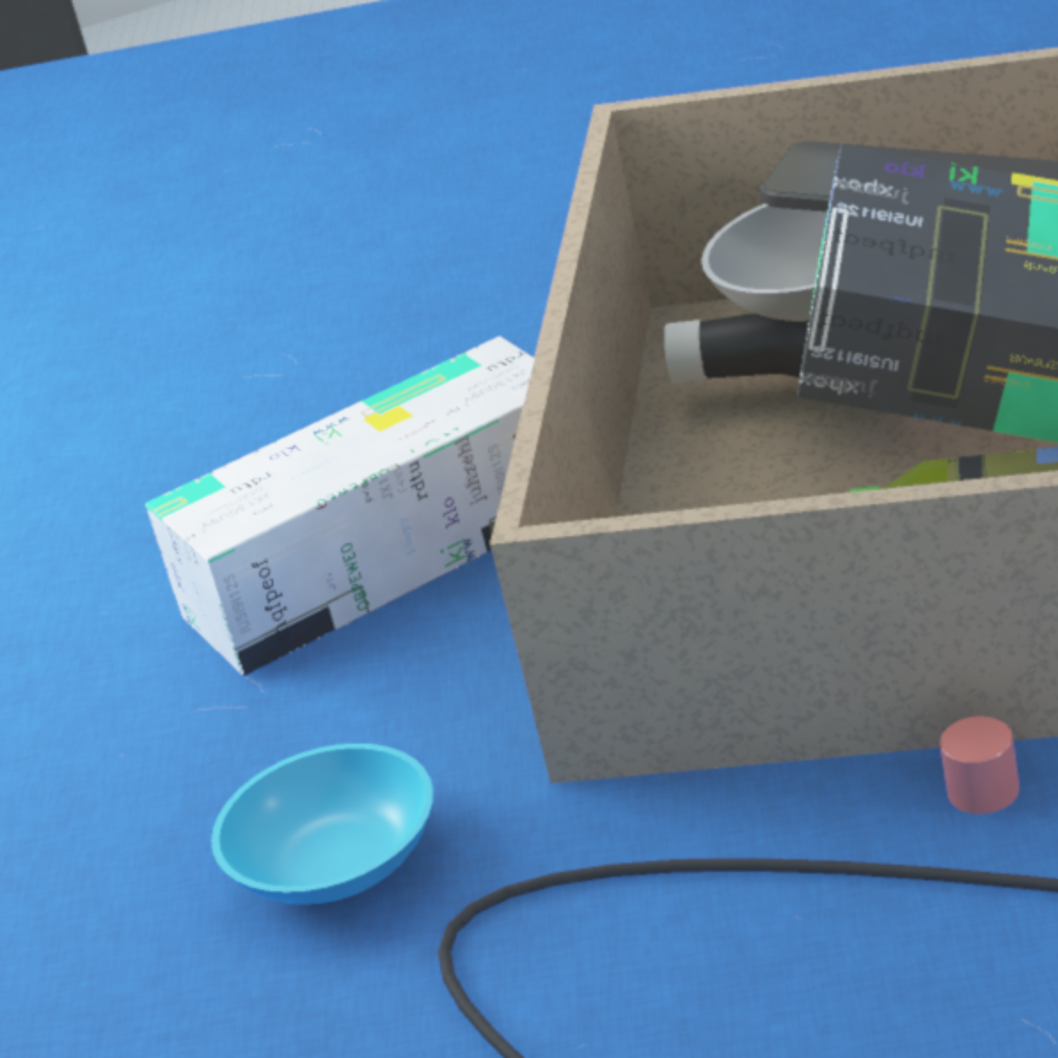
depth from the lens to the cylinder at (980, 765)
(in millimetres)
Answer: I'd say 1030mm.
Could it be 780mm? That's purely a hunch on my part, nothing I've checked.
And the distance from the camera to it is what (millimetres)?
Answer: Approximately 1030mm.
